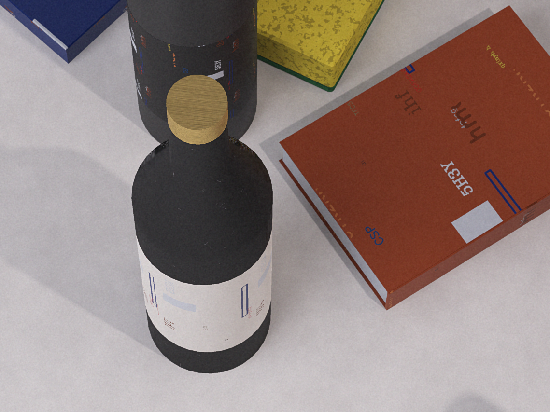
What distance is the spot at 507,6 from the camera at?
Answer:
144.3 centimeters.
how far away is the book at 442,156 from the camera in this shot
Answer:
136.9 centimeters.
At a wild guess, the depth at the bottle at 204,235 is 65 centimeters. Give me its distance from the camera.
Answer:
115.8 centimeters.
